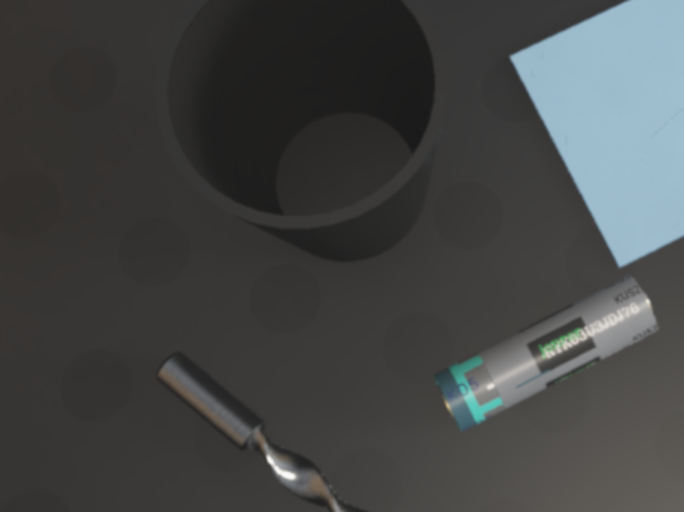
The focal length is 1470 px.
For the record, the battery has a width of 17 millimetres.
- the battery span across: 17 millimetres
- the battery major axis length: 63 millimetres
